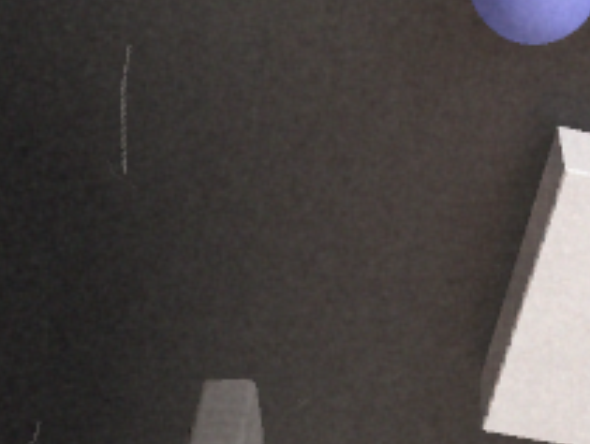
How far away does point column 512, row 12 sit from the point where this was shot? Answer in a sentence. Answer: The range from the camera to point column 512, row 12 is 10.7 inches.
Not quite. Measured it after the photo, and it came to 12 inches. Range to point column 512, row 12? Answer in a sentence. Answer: Point column 512, row 12 is at a depth of 12 inches.
